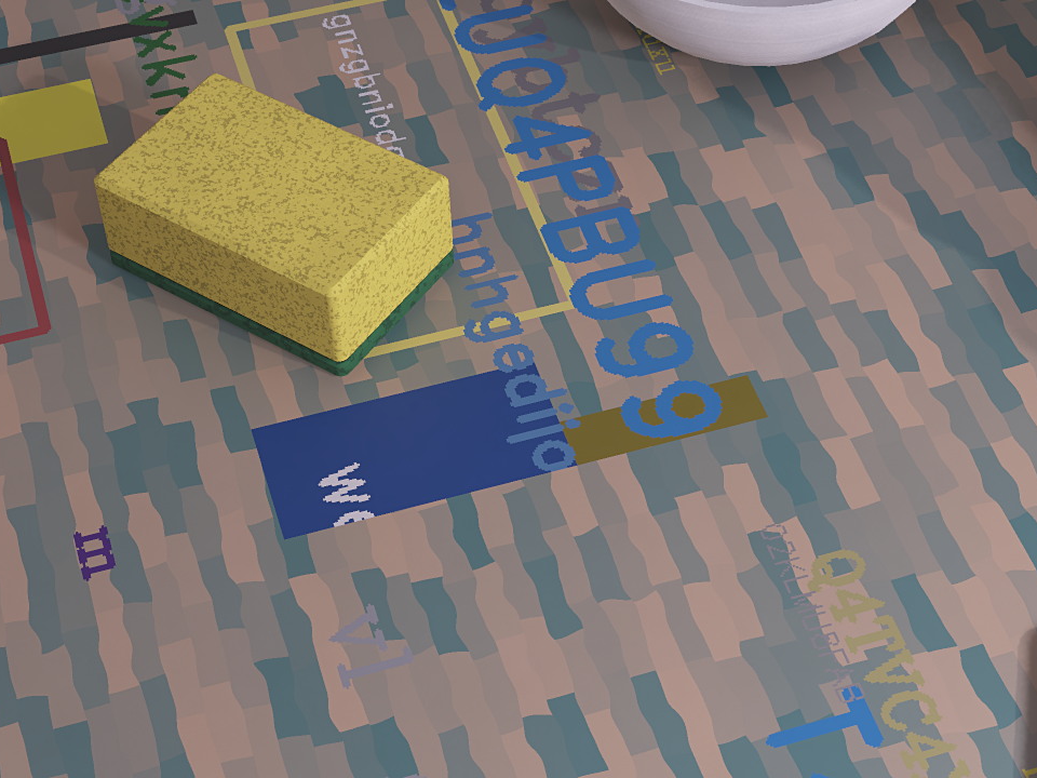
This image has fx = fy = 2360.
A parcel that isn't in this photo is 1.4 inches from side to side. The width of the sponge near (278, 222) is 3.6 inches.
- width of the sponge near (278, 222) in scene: 3.6 inches
